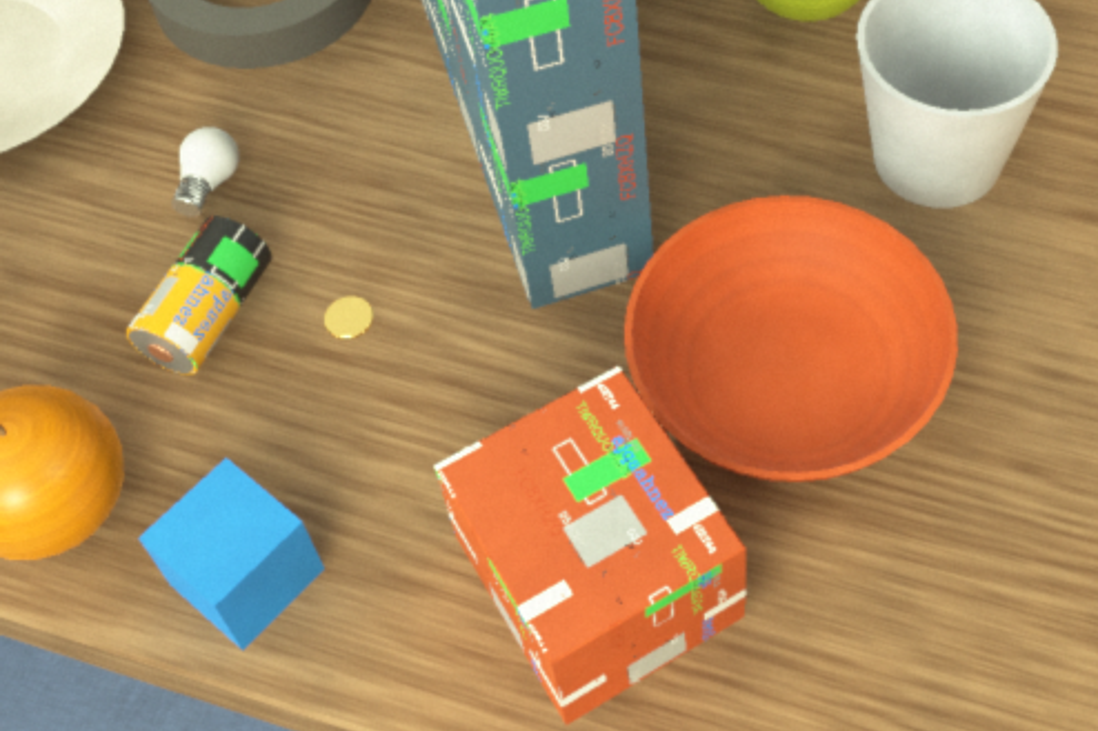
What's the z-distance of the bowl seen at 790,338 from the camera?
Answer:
69.6 cm
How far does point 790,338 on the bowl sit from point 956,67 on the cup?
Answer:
15.5 cm
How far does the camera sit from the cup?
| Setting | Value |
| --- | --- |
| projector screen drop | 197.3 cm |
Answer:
75.3 cm
